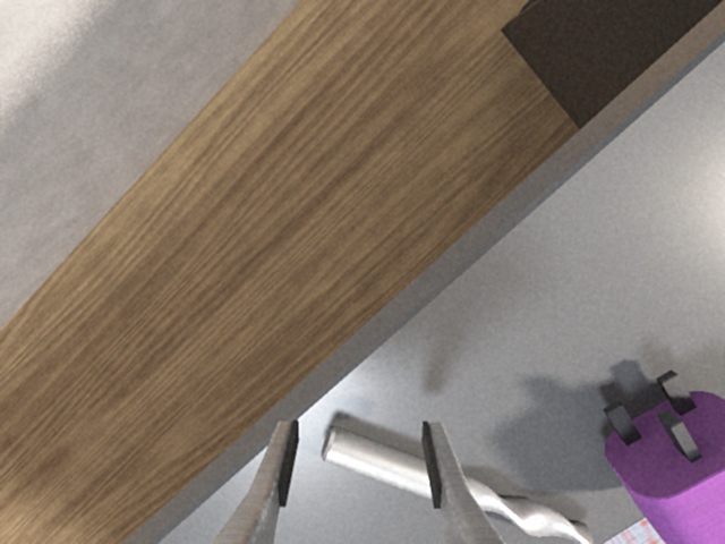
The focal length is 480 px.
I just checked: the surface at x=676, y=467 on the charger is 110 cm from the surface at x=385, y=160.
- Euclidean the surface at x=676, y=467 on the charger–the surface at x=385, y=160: 110 cm
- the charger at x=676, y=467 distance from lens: 21.9 cm
